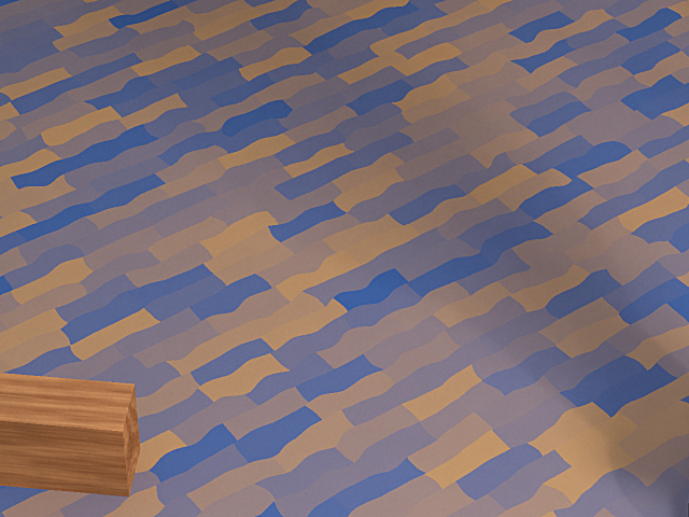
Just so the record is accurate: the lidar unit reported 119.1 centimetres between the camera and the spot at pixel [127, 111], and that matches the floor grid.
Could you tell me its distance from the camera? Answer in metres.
1.191 metres

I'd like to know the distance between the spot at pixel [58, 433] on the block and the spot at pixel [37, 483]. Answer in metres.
0.046 metres

